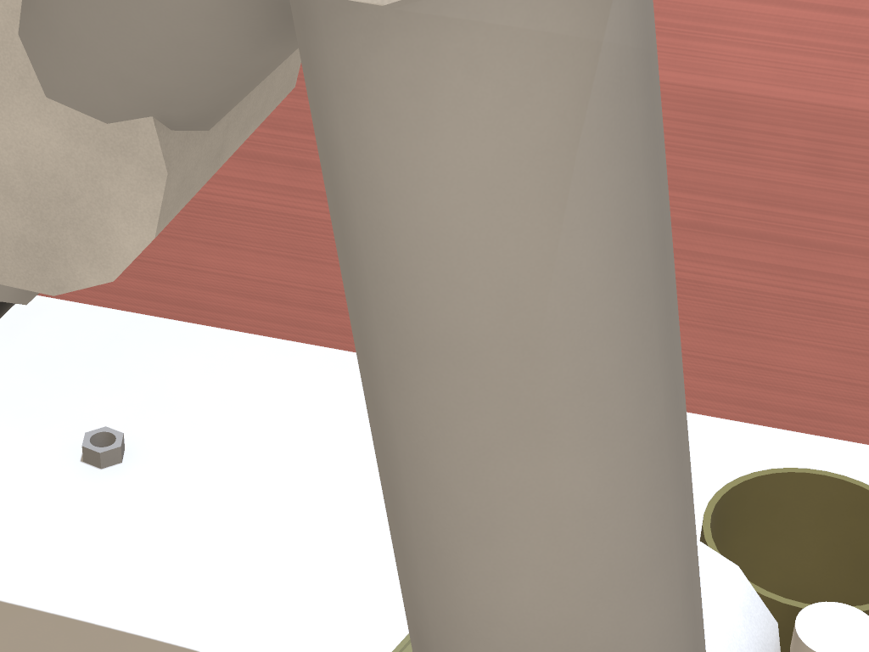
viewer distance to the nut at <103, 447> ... 0.86m.
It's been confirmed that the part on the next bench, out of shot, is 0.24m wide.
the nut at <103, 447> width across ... 0.02m.
